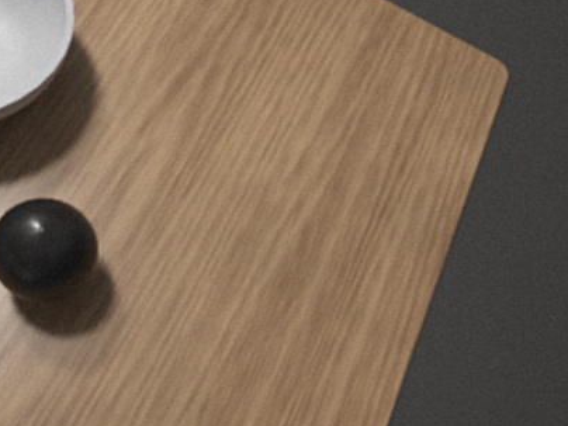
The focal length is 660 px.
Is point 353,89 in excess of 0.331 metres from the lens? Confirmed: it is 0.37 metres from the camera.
yes

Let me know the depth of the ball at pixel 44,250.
0.244 metres

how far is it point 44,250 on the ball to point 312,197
0.14 metres

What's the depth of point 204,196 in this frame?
0.318 metres

